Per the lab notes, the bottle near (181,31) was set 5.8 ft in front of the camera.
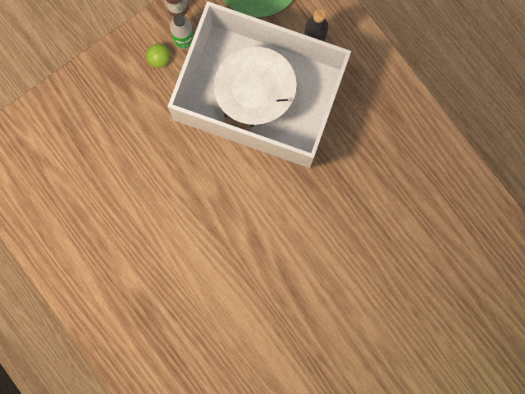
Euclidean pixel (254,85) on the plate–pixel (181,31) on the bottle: 0.6 ft
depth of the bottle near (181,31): 5.8 ft
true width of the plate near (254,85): 0.5 ft
